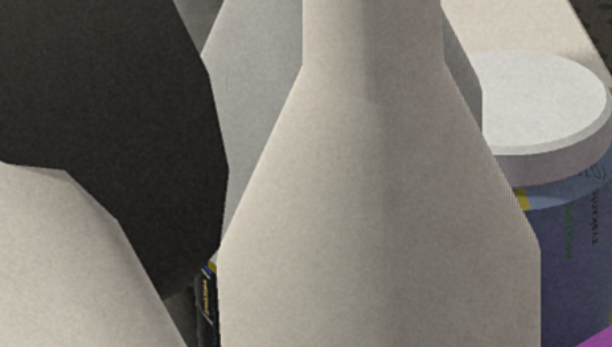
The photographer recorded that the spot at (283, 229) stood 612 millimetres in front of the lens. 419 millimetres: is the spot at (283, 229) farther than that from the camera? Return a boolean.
true

